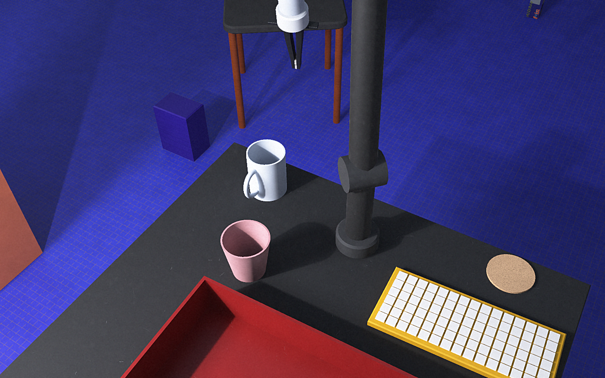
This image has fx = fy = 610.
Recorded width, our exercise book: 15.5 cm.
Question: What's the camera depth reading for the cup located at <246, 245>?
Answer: 112.6 cm

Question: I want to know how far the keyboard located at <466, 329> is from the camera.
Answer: 101.1 cm

